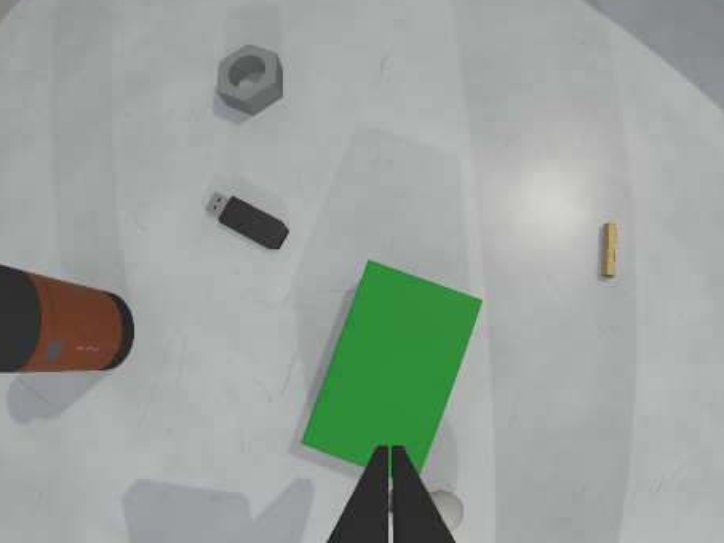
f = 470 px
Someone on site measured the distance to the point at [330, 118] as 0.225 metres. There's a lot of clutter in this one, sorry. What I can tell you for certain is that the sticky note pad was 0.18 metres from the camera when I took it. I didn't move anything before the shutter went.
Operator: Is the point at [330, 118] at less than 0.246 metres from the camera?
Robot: yep
